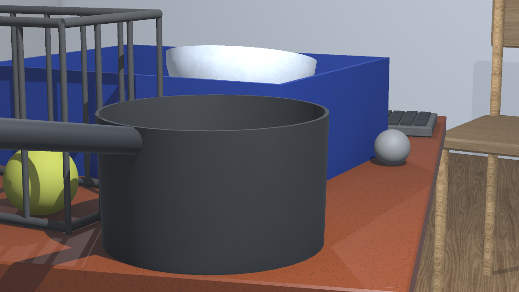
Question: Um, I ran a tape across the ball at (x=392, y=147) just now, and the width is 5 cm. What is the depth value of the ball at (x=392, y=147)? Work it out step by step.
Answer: Physical size = 5.0 cm (given)
Endpoints: (374, 147), (410, 147)
Size in pixels = 410 - 374 = 36 px
Focal length ≈ 990 px
Distance = focal length · physical size / size in pixels = 990 · 5.0 / 36 = 137.5 cm
